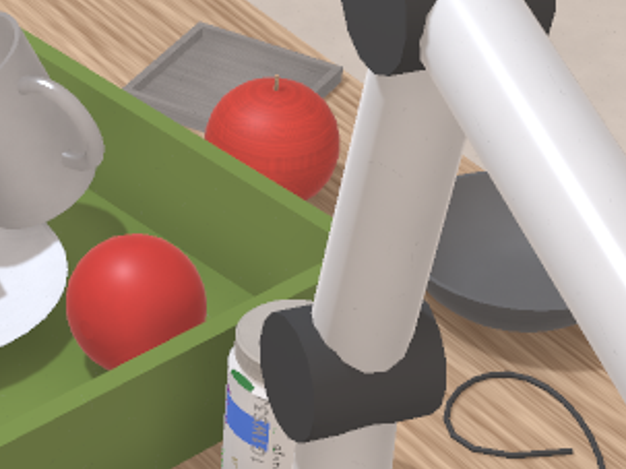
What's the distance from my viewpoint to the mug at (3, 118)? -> 1.612m
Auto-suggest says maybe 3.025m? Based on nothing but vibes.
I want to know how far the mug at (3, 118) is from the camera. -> 1.612m
